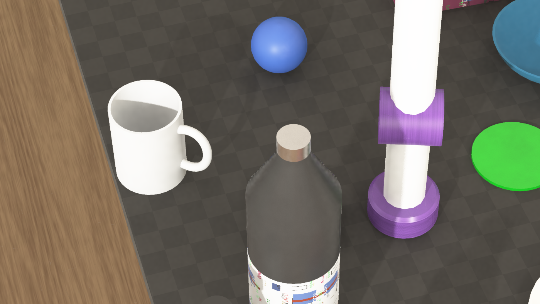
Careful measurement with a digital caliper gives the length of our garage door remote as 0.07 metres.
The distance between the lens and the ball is 1.73 metres.
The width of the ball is 0.07 metres.
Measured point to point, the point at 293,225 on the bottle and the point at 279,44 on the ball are 0.45 metres apart.
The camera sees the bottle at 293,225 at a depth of 1.33 metres.
